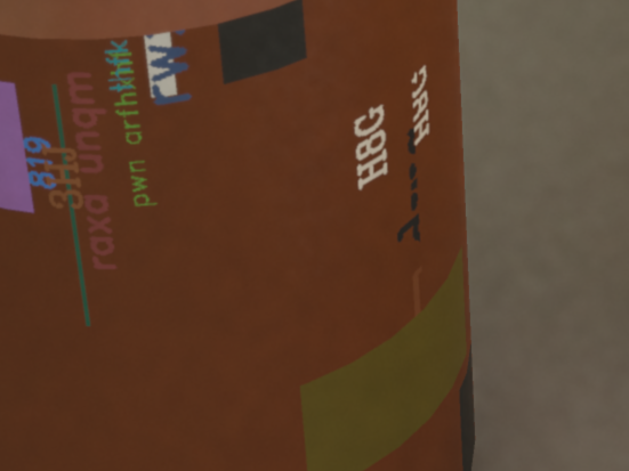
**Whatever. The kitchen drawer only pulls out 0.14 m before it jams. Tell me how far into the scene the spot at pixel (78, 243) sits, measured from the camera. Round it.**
0.36 m

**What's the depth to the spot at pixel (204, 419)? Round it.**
0.38 m

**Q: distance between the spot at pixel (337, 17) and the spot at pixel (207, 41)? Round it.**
0.02 m

